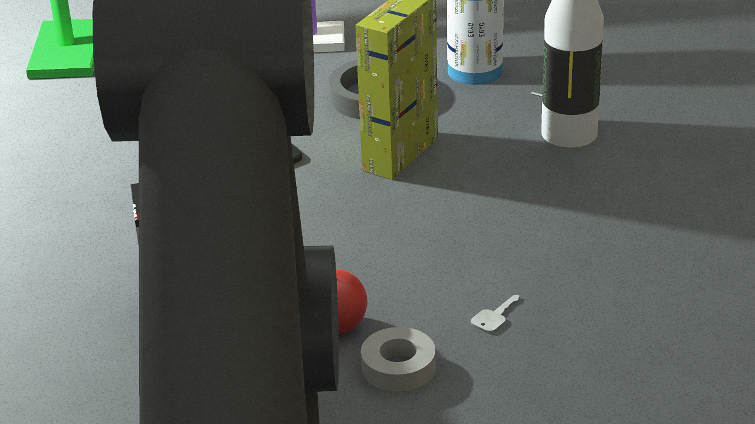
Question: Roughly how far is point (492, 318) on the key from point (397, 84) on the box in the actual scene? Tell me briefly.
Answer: Estimated: 28 cm.

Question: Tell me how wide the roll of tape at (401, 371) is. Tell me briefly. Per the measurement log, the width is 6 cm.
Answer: 6 cm

